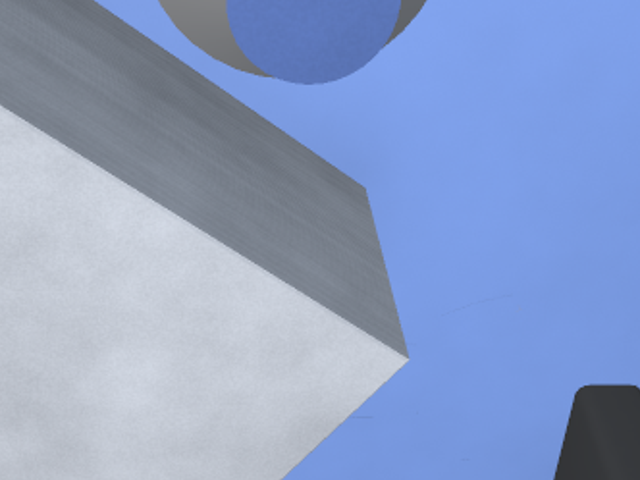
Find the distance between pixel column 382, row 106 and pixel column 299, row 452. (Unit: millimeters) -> Approximately 123 mm.
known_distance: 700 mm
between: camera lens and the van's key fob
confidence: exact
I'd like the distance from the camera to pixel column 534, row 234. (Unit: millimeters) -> Approximately 381 mm.
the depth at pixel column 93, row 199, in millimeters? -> Approximately 244 mm.
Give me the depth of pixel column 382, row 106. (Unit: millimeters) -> Approximately 348 mm.
